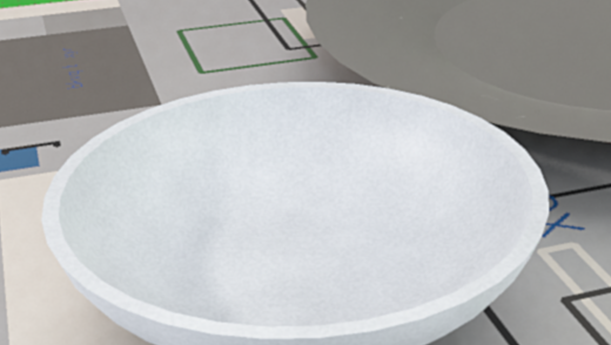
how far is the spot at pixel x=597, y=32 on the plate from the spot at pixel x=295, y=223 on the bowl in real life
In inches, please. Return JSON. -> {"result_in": 5.8}
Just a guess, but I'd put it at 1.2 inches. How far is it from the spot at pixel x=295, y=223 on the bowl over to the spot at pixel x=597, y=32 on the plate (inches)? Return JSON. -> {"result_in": 5.8}
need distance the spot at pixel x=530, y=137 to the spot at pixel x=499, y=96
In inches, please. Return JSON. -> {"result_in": 0.6}
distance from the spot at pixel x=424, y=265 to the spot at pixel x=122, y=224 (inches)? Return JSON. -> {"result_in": 2.5}
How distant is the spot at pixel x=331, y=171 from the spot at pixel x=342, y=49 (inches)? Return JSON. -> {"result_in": 2.3}
